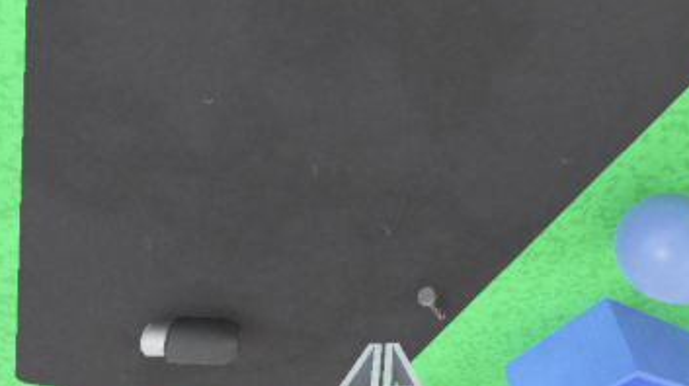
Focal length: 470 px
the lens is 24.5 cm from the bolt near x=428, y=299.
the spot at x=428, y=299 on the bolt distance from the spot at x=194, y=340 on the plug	12.1 cm
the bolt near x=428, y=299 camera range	24.5 cm
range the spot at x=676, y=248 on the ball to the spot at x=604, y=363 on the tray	10.4 cm
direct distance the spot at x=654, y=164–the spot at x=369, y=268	14.4 cm
